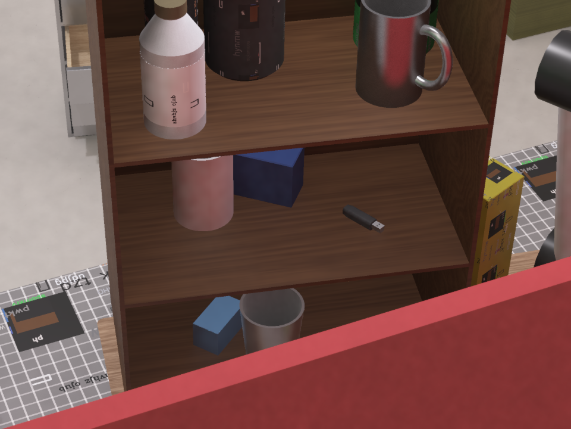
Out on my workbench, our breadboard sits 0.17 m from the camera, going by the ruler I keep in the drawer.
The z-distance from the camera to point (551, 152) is 2 m.
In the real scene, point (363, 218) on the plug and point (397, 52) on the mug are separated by 0.25 m, point to point.
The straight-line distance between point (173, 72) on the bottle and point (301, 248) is 0.3 m.
